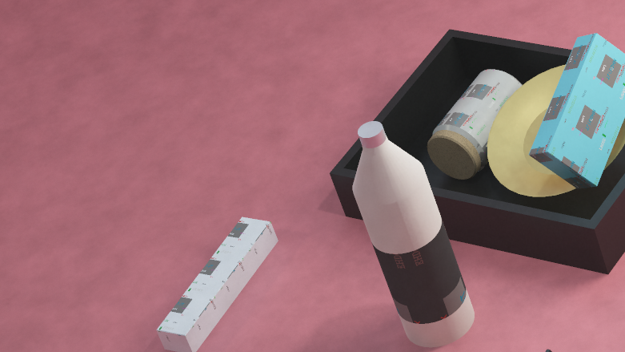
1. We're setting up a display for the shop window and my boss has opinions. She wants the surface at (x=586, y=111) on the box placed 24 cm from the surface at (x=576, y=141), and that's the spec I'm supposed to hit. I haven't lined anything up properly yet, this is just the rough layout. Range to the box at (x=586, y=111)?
The box at (x=586, y=111) is at a depth of 346 cm.
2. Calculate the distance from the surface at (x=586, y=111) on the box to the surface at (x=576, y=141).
Going straight from the surface at (x=586, y=111) on the box to the surface at (x=576, y=141) covers 4 cm.
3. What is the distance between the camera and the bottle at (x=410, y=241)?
The bottle at (x=410, y=241) has a depth from the camera of 331 cm.
